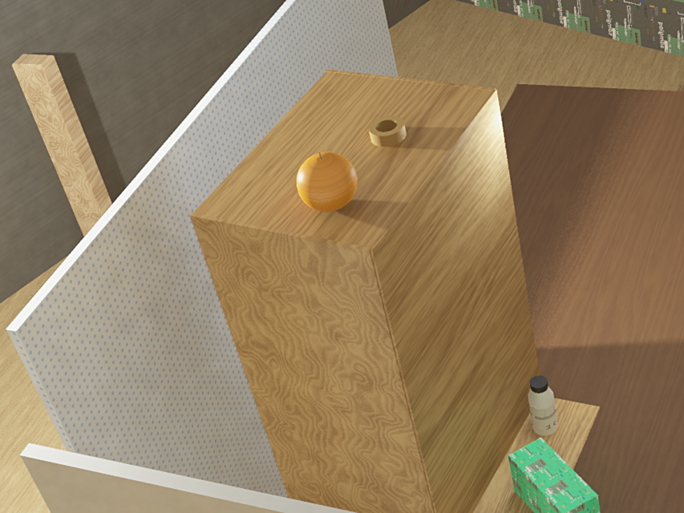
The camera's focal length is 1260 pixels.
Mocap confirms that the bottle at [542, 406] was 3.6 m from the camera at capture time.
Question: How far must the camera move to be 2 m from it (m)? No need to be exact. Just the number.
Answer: 1.6

